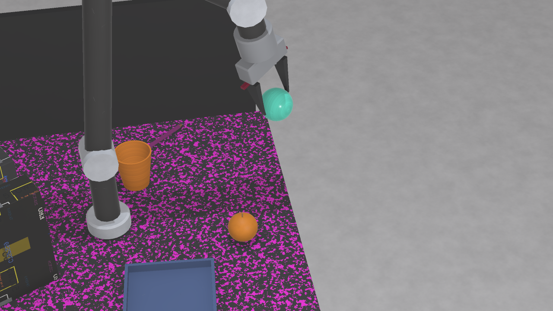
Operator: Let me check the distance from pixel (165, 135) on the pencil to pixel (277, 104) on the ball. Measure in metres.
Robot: 0.41 m
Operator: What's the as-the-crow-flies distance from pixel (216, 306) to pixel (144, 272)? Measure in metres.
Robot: 0.18 m
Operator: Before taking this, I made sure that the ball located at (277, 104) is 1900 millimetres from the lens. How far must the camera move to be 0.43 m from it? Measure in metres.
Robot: 1.47 m
